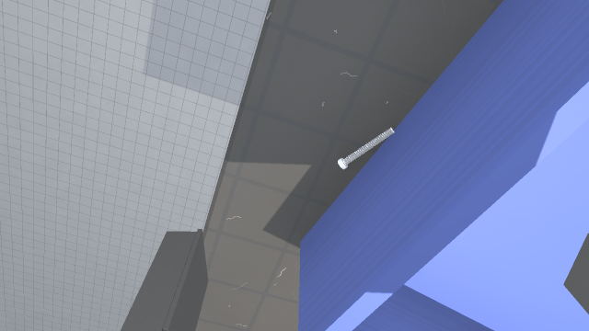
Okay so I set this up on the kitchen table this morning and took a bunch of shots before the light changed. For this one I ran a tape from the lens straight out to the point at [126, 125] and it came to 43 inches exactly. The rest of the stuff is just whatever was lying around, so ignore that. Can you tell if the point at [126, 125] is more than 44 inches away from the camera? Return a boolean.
false
